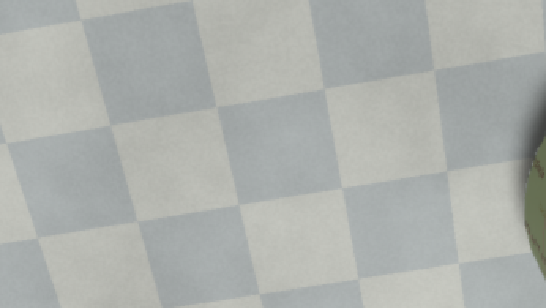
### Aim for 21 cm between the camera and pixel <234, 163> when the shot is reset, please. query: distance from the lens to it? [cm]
23.8 cm

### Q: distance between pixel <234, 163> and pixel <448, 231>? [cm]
6.3 cm

